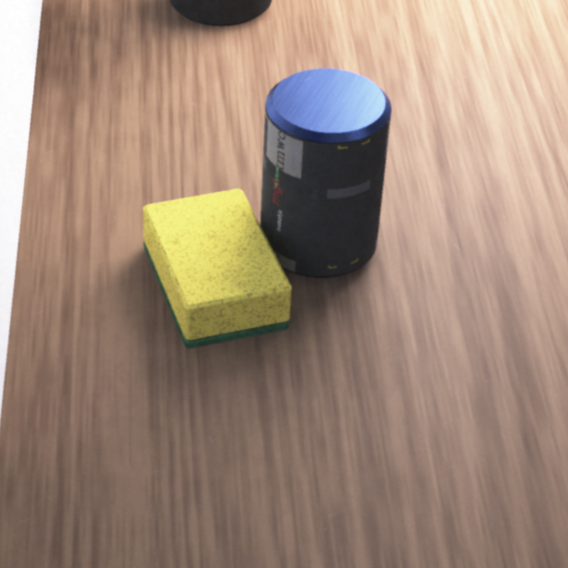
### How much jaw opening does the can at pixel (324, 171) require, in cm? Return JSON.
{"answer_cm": 7.2}

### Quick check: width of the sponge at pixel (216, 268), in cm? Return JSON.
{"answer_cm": 7}

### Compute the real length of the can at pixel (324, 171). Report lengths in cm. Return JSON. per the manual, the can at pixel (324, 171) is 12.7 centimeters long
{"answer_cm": 12.7}

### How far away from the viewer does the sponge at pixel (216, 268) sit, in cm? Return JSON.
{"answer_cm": 92.5}

